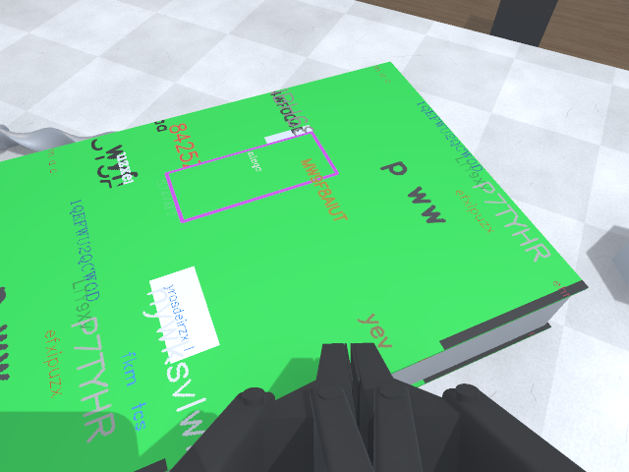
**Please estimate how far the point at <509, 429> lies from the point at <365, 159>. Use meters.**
0.12 m

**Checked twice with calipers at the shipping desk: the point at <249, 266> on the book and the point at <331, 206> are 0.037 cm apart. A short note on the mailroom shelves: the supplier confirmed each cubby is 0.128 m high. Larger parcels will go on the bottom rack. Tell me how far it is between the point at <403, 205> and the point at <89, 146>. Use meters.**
0.124 m

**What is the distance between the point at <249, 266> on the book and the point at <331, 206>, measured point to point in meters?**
I think there's been a mix-up: it looks like 0.037 m, not 0.037 cm.

